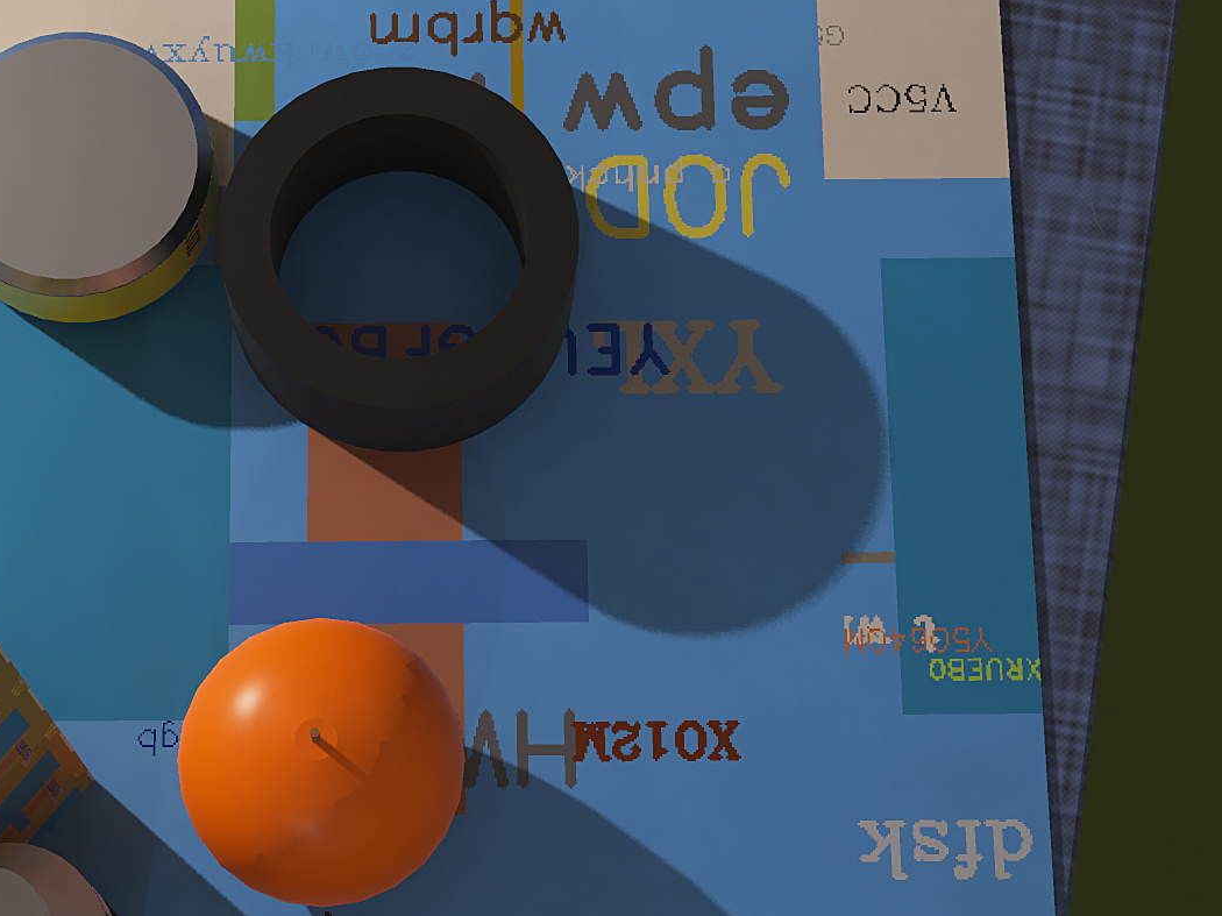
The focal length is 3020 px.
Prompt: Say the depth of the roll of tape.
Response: 36.1 in

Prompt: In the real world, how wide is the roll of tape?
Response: 4.1 in

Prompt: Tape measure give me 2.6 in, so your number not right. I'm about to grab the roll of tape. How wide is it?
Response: 2.6 in

